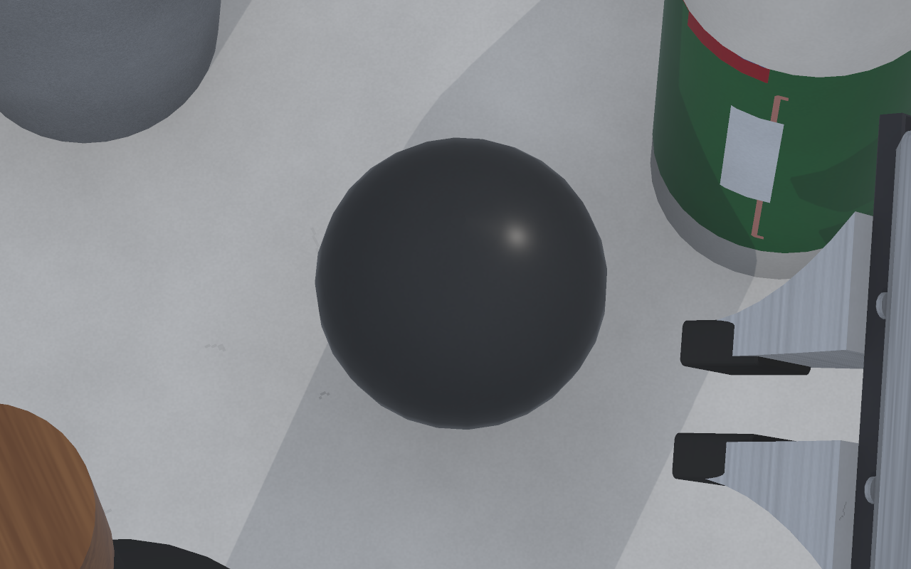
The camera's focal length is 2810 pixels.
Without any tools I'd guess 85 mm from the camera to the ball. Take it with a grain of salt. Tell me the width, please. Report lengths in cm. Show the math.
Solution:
Depth: about 63.1 cm
Edges: (318, 304), (605, 262)
Span in the image = sqrt((605 - 318)^2 + (304 - 262)^2) = 290 px
Actual span = depth * span in the image / focal length = 63.1 * 290 / 2810 = 6.5 cm
